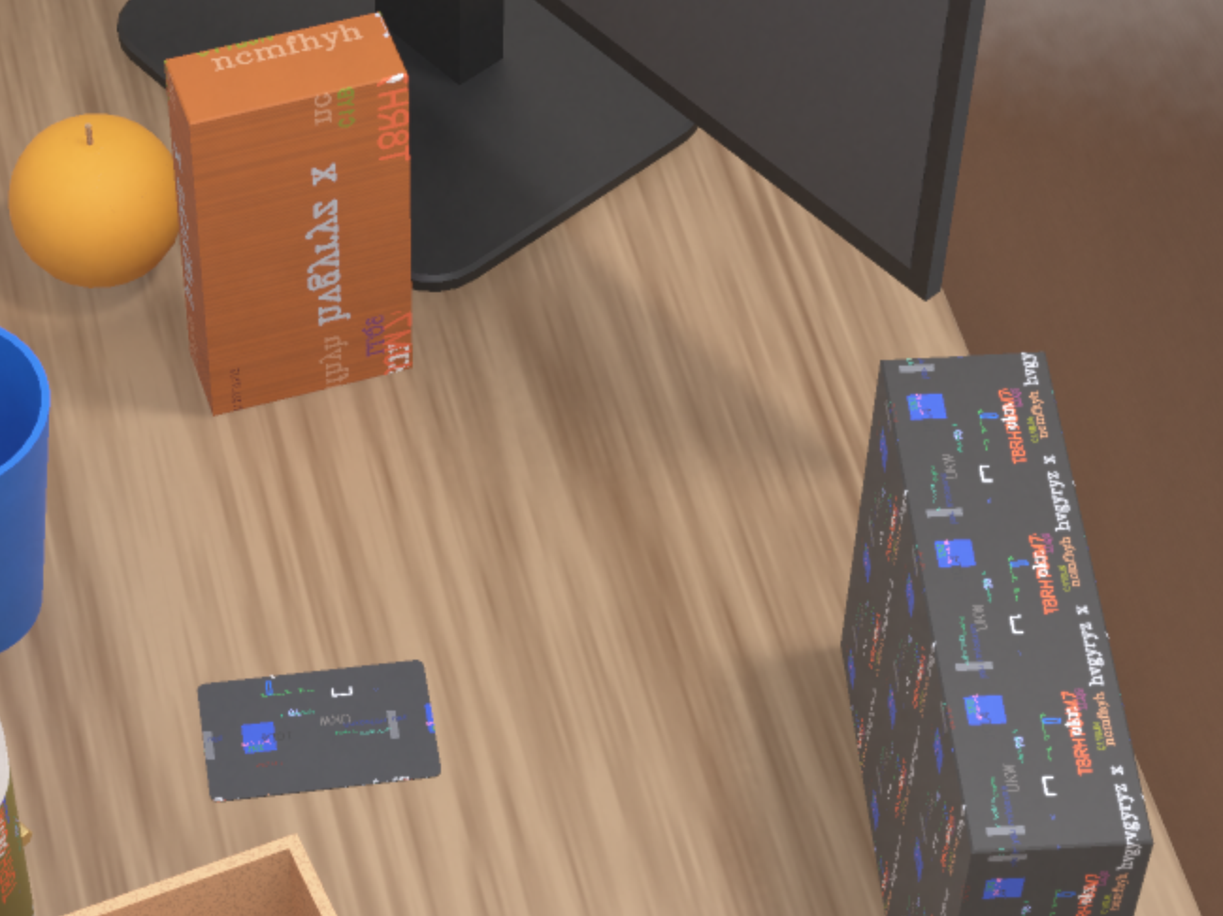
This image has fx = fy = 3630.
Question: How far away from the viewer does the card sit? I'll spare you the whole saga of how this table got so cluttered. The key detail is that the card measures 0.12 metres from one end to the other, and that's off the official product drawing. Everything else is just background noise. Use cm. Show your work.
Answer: Physical size ≈ 12.0 cm, as given
Endpoints: (205, 743), (431, 717)
Size in the image = √((431 − 205)² + (743 − 717)²) = 227 px
Distance = focal length × physical size ÷ size in the image = 3630 × 12.0 ÷ 227 = 191.9 cm
